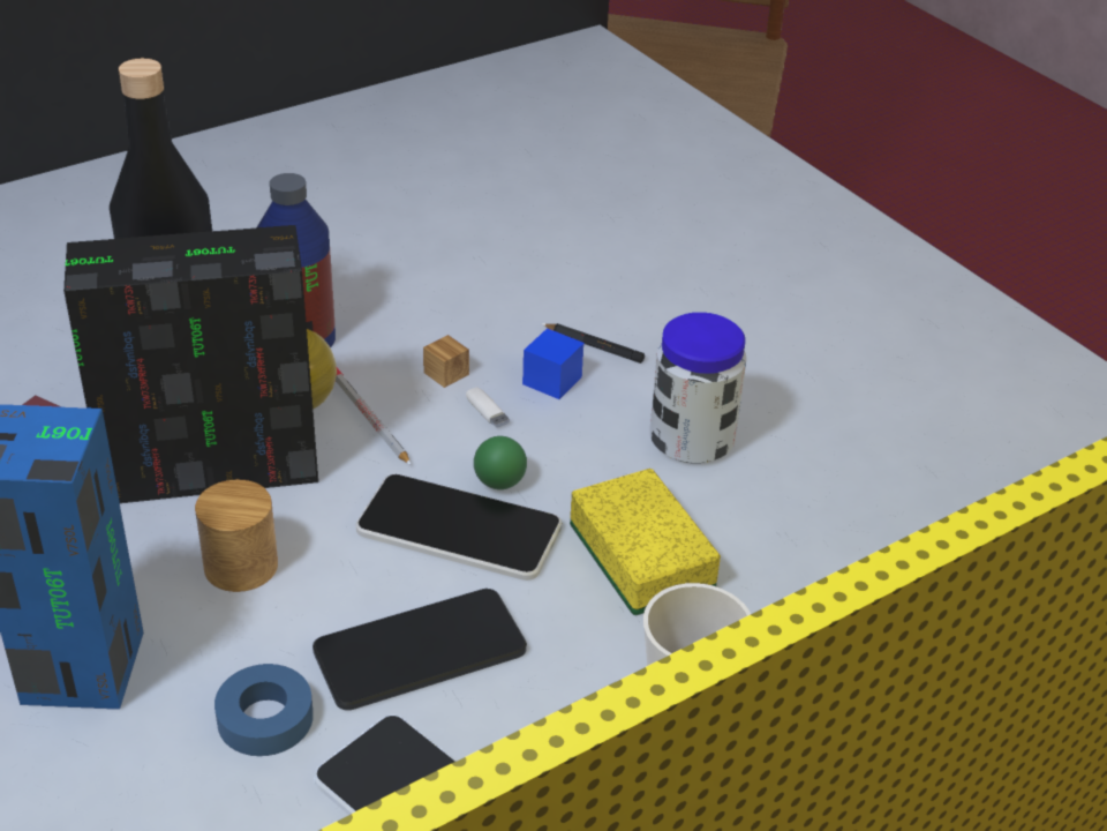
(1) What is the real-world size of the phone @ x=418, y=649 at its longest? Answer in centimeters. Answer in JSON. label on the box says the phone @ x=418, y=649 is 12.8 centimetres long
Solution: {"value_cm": 12.8}
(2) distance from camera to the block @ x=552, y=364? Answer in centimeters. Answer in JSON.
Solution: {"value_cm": 120.5}
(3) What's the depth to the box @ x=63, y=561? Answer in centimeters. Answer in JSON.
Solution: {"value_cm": 88.9}
